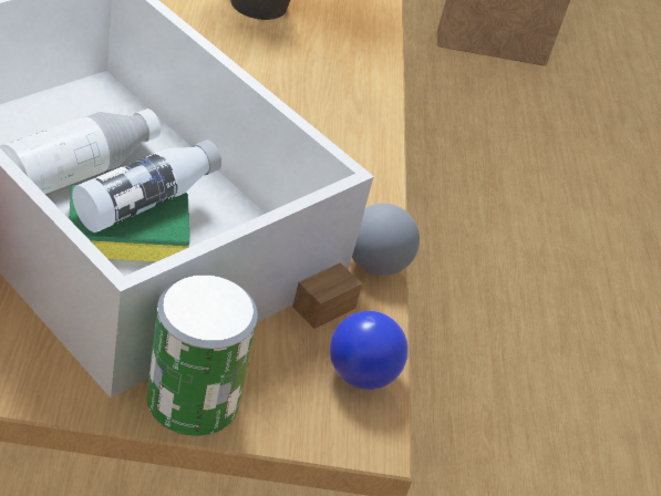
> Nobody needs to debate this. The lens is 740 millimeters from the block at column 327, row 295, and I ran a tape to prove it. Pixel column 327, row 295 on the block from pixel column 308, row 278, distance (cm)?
About 1.8 cm
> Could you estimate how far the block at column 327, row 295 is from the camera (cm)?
74 cm
